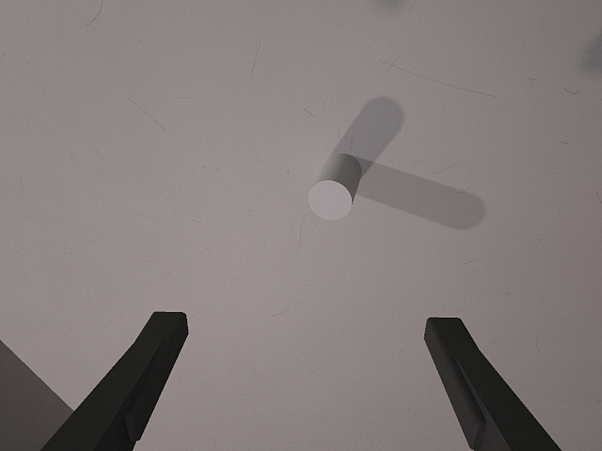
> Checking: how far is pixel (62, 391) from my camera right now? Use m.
~0.364 m
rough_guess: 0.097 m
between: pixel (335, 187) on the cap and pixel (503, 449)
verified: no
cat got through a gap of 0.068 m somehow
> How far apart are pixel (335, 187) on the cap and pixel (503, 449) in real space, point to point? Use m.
~0.095 m
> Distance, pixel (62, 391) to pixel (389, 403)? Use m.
~0.312 m
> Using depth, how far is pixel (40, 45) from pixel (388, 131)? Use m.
~0.165 m
